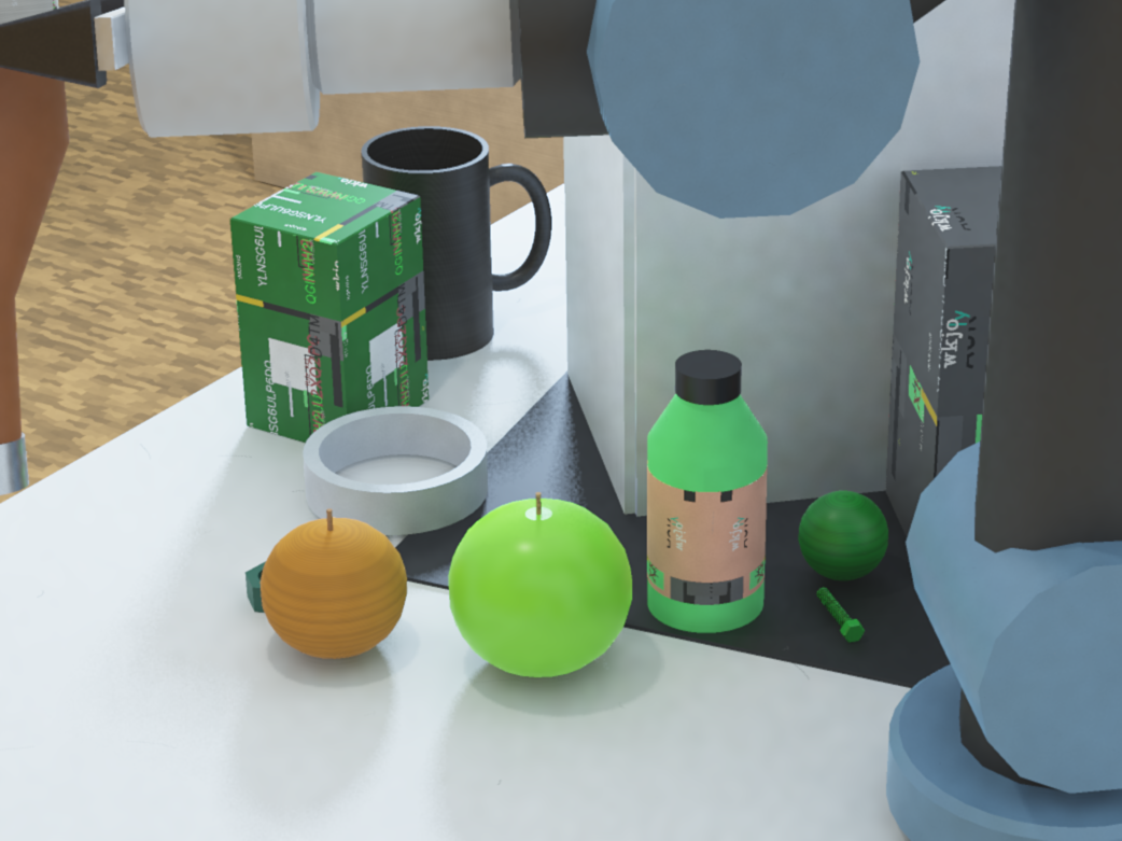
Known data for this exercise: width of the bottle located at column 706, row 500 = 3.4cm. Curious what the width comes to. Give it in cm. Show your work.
Physical size = 3.4 cm, as given
Answer: 3.4 cm
